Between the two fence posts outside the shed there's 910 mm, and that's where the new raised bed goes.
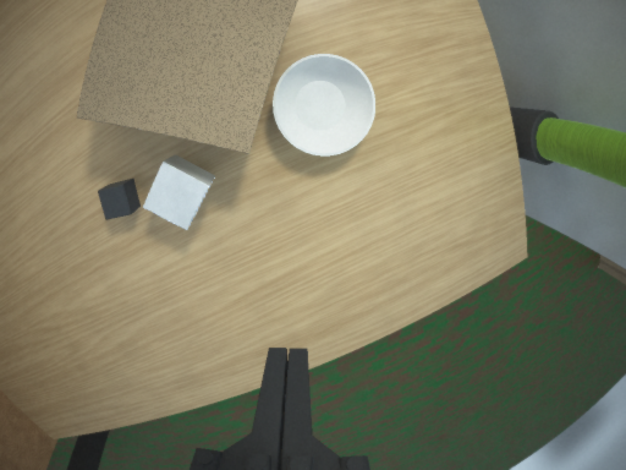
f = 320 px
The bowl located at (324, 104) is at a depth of 352 mm.
